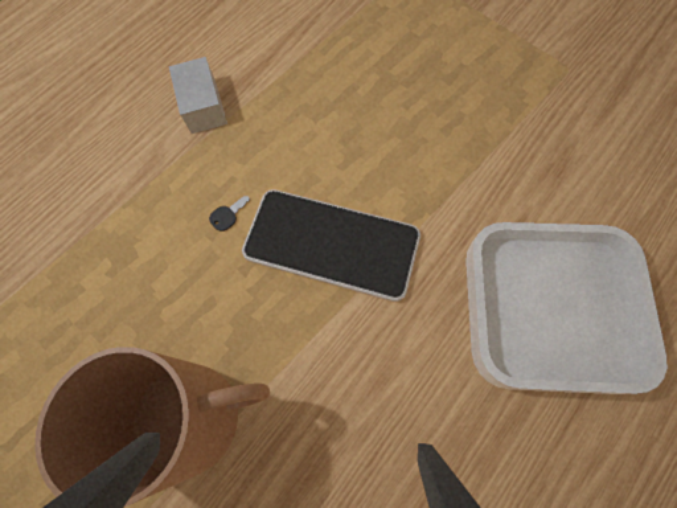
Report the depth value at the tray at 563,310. 35.2 centimeters
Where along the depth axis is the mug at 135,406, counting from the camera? 33.2 centimeters
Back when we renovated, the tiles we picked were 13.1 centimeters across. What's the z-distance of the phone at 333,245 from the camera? 37.2 centimeters
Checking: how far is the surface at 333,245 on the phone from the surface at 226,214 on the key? 10.5 centimeters
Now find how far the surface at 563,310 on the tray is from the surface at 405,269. 13.6 centimeters
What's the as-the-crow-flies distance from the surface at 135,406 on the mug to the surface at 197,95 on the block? 28.2 centimeters
